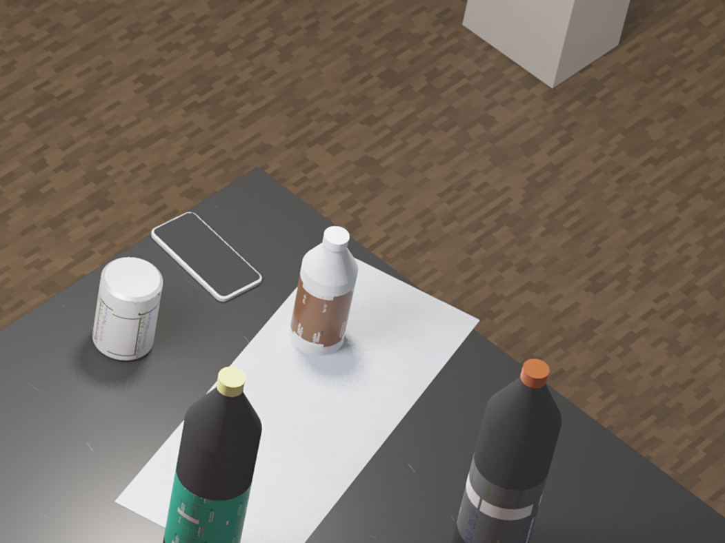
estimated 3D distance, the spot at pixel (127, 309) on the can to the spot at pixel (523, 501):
54 cm
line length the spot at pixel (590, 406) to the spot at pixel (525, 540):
112 cm
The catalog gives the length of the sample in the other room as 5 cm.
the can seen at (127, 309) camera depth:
459 cm
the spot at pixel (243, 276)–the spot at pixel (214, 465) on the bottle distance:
55 cm
